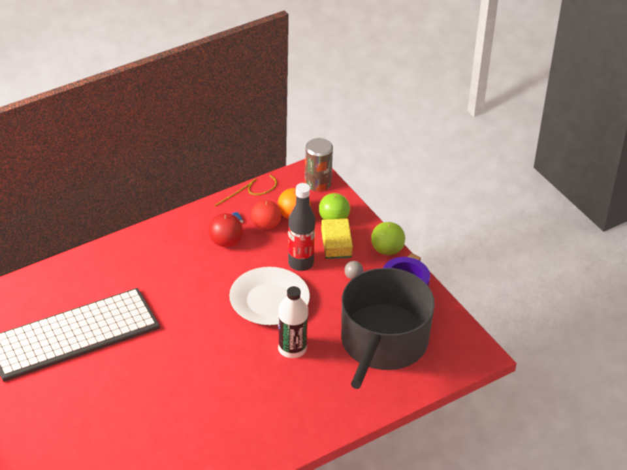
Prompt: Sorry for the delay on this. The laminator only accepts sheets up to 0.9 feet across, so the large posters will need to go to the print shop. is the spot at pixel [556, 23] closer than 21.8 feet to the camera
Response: Yep.

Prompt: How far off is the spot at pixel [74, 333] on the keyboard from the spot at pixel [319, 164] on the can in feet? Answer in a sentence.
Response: From the spot at pixel [319, 164] on the can to the spot at pixel [74, 333] on the keyboard it is 2.4 feet.

